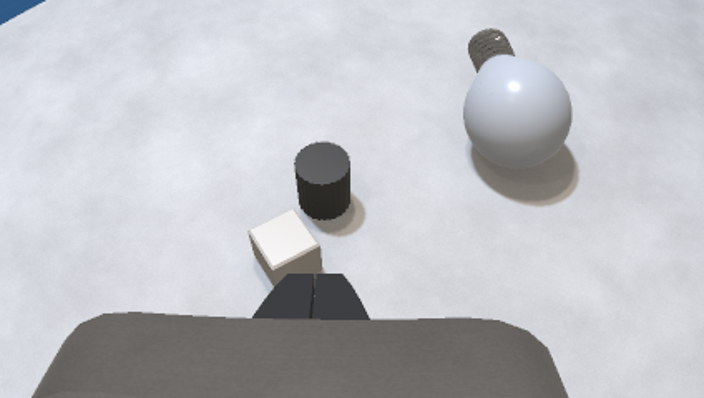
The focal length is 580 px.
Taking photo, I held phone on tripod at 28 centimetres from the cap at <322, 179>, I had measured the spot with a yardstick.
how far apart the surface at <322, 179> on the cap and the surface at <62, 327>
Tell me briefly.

Straight line: 15.3 centimetres.

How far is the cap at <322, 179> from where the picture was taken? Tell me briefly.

The answer is 28 centimetres.

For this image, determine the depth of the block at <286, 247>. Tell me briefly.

Depth: 26.4 centimetres.

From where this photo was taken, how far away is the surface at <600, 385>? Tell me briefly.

It's 24.6 centimetres away.

